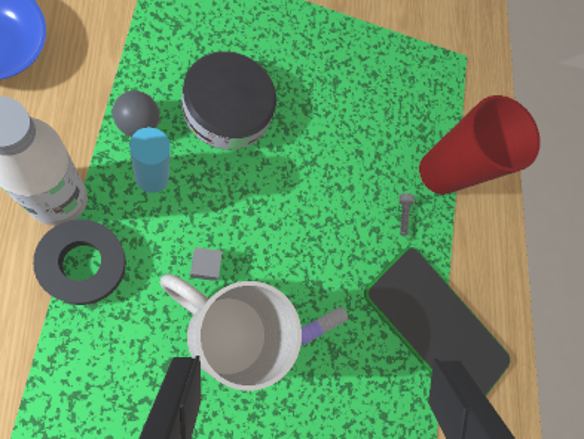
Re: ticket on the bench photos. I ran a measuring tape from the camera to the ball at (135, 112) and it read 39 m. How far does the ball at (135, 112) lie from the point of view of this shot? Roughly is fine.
Roughly 39 cm. The 39 m figure must have the wrong number or unit.

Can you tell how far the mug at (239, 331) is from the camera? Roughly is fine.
Maybe 40 cm.

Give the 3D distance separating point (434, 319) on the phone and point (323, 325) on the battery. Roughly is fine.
It comes to 12 cm.

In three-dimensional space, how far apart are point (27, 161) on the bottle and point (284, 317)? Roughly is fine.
It's about 19 cm.

